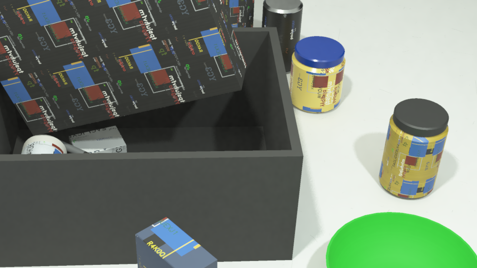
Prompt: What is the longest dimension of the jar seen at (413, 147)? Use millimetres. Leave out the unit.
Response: 140

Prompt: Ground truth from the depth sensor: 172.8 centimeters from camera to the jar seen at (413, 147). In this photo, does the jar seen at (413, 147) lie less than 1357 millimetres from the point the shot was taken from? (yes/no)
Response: no

